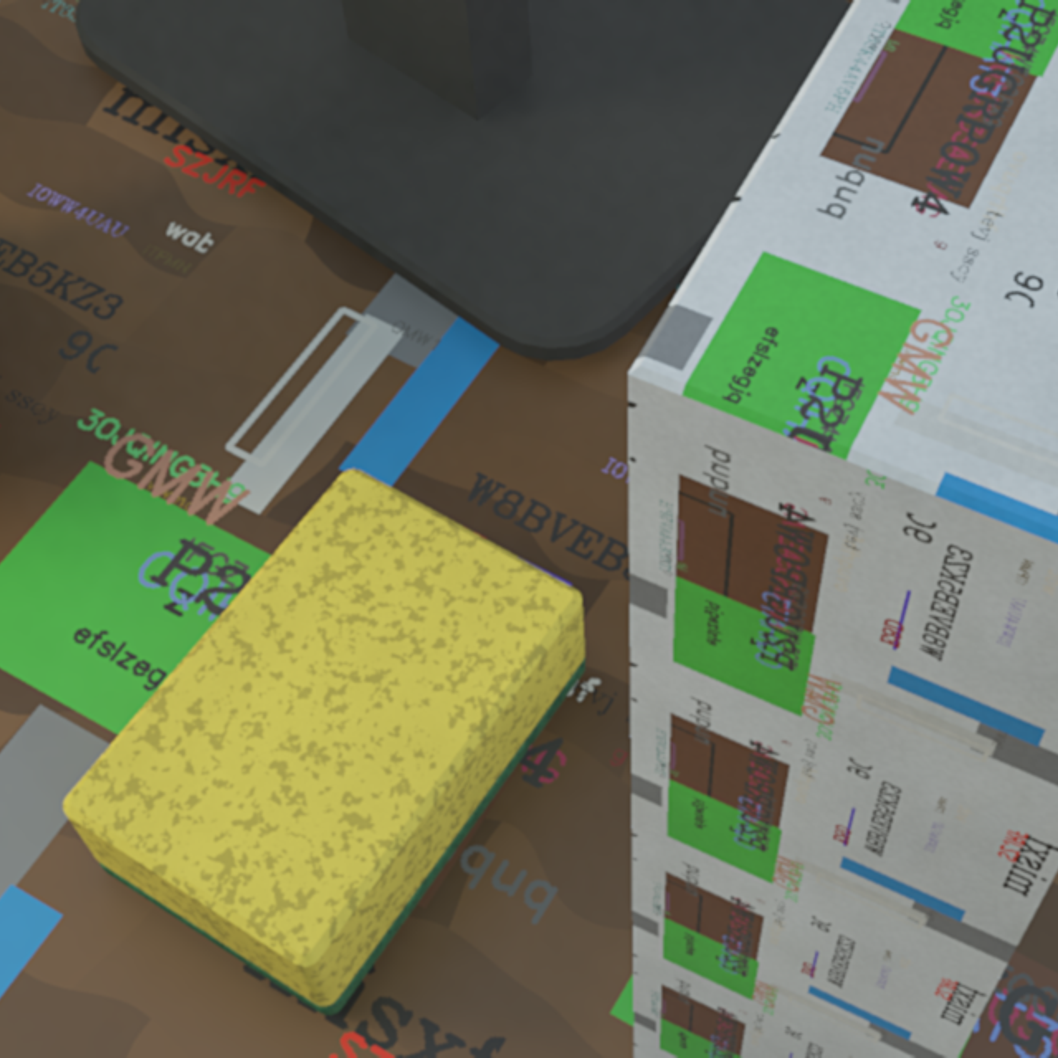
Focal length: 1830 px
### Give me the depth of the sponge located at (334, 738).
0.416 metres

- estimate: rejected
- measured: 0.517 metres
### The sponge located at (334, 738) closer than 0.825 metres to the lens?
yes

